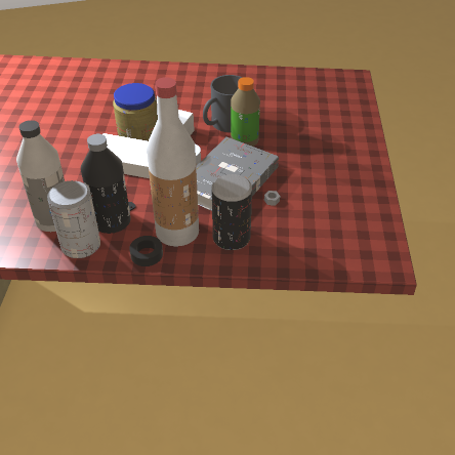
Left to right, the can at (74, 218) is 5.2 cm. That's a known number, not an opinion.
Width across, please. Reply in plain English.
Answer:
5.2 cm wide.
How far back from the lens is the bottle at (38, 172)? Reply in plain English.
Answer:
It's 80.4 cm away.
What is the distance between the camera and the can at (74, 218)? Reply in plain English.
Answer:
78.9 cm.
